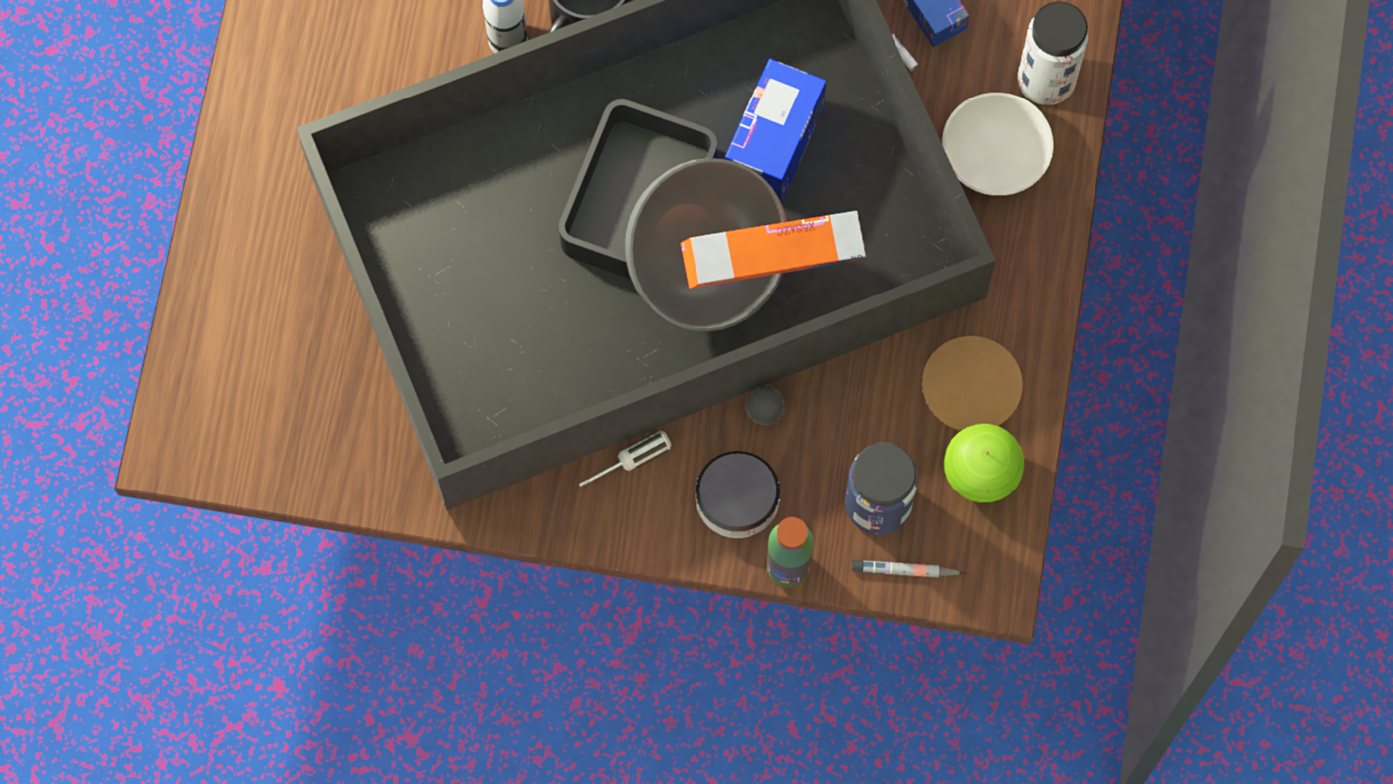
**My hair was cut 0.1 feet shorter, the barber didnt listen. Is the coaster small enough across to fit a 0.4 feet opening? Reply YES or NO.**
YES

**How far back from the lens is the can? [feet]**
11.2 feet

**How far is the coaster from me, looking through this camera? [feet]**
11.4 feet

